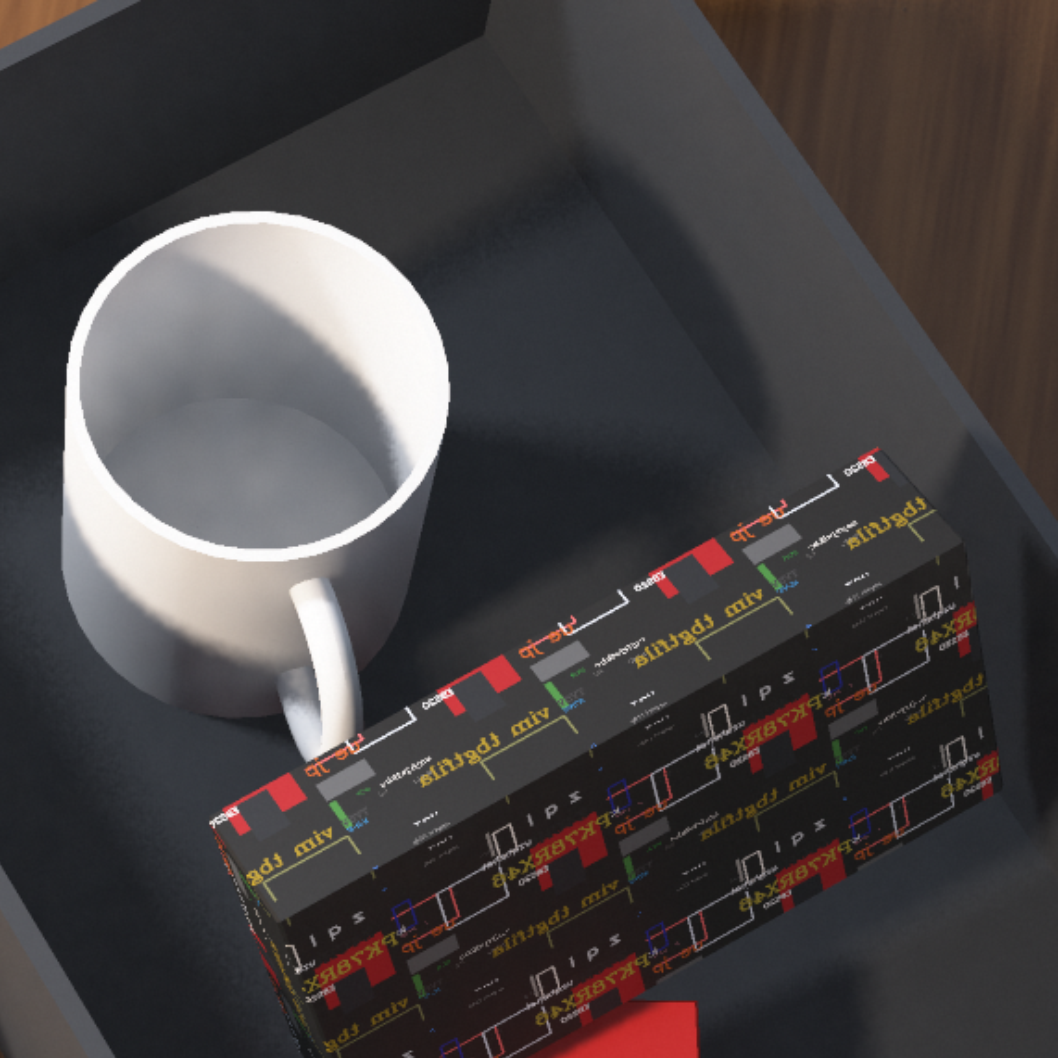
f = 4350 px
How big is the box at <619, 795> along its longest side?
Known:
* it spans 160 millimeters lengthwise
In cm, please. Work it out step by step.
Real size = 16.0 cm (from the question)
So the length is 16.0 cm.
